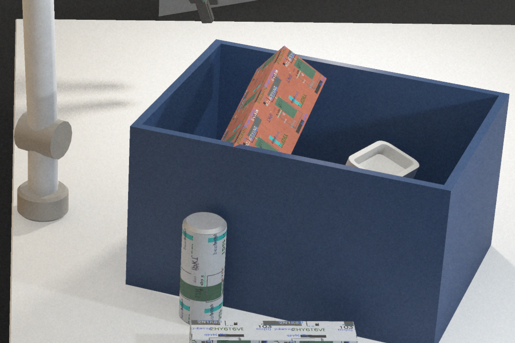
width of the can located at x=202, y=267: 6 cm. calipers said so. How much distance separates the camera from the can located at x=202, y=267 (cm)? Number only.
276
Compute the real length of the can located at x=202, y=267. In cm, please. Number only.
15
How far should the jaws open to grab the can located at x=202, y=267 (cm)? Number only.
6
